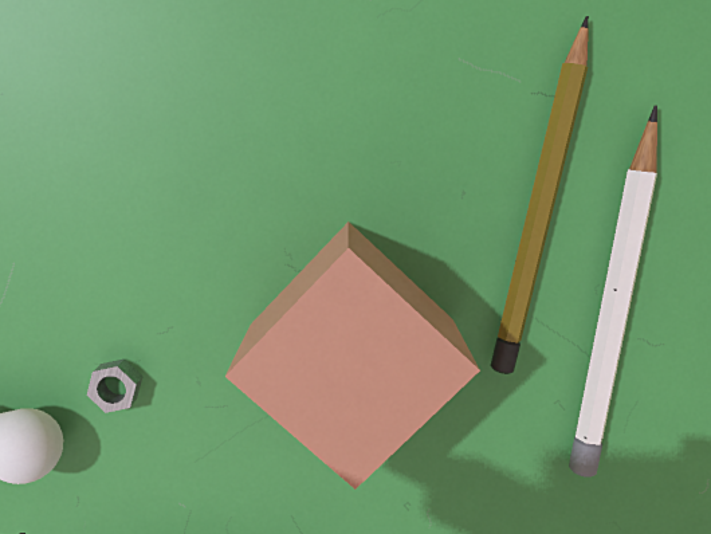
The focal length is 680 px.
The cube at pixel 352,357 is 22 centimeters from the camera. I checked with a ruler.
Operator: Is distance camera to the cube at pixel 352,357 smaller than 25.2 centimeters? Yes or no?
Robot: yes
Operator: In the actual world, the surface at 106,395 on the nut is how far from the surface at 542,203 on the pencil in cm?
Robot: 19.3
